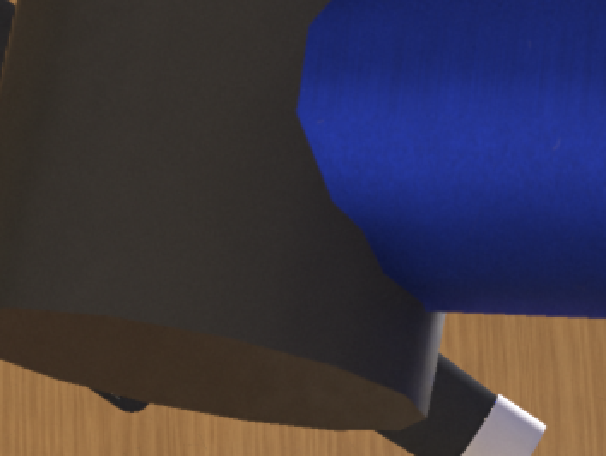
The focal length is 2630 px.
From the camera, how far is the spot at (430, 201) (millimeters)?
About 509 mm from the camera.
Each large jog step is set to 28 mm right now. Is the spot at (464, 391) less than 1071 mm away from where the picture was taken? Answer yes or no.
Yes.
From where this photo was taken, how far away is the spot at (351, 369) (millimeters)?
About 517 mm from the camera.
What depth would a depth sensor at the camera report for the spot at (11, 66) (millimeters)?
Depth: 545 mm.
